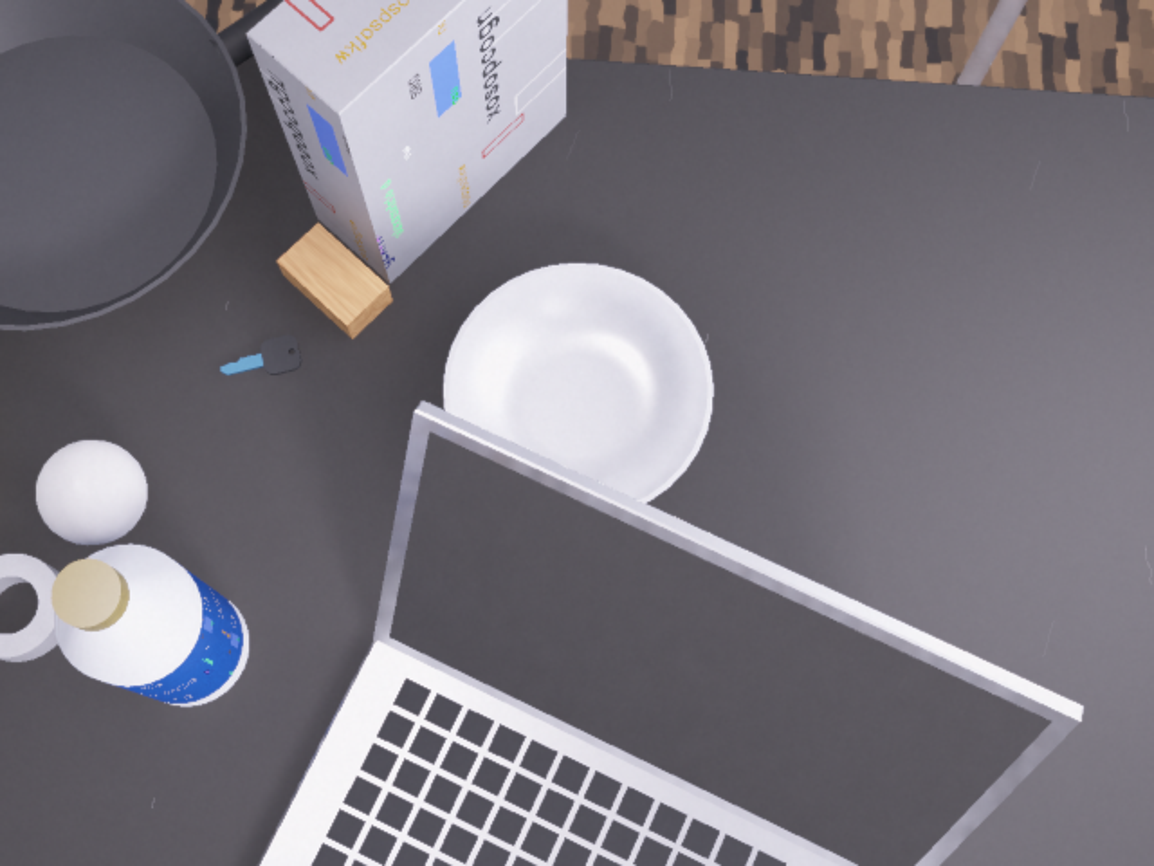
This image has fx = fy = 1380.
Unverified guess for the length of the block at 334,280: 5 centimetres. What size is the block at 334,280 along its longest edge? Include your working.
Depth ≈ 80.8 cm
Opposite edges: (296, 244), (374, 316)
Size in the image = √((374 - 296)² + (316 - 244)²) = 106 px
True size = depth × size in the image / focal length = 80.8 × 106 / 1380 = 6.2 cm
